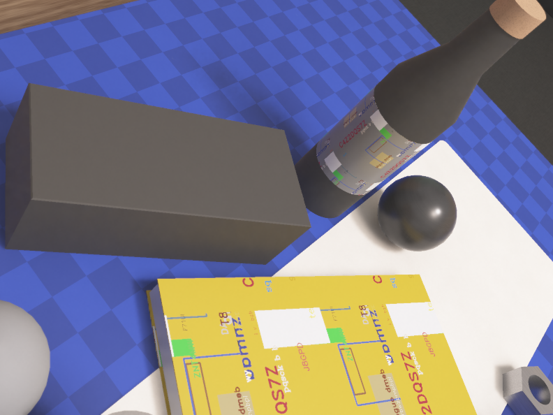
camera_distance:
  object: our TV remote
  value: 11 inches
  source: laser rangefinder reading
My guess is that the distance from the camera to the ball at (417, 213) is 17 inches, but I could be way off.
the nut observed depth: 20 inches.
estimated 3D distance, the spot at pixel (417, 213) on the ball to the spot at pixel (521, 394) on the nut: 7 inches.
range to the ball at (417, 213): 21 inches.
